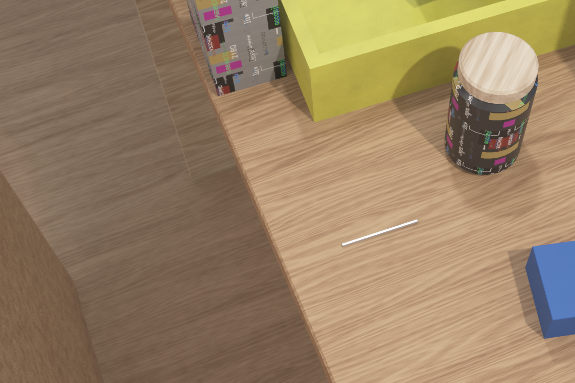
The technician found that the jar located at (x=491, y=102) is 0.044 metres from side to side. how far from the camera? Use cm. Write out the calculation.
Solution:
Real size = 4.4 cm (given)
Edge pixels: (450, 96), (530, 109)
Size in pixels = √((530 − 450)² + (109 − 96)²) = 81 px
Focal length ≈ 920 px
Distance from the camera = focal length × real size / size in pixels = 920 × 4.4 / 81 = 50.0 cm
